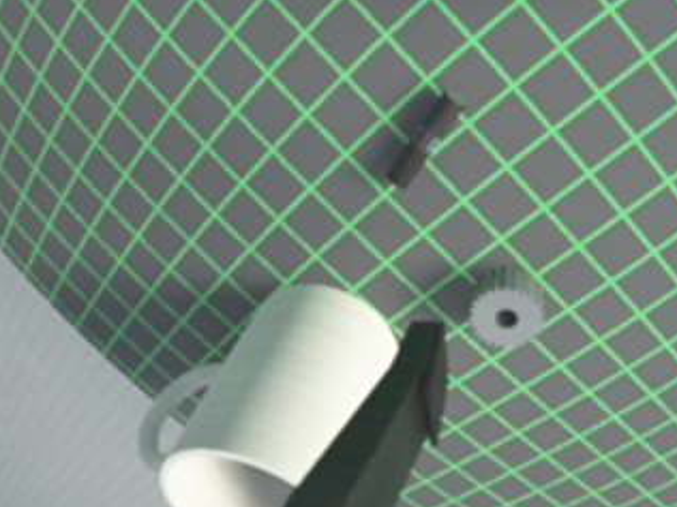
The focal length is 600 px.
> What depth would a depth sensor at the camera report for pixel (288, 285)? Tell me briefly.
Maybe 0.294 meters.
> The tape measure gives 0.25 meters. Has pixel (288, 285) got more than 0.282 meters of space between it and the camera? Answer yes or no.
no
